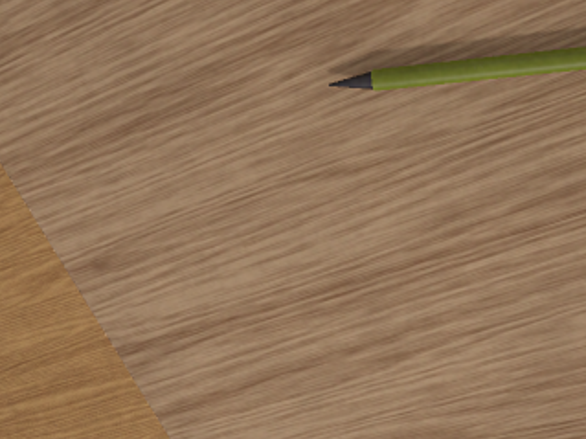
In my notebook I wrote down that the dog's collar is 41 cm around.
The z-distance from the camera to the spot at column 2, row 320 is 135.6 cm.
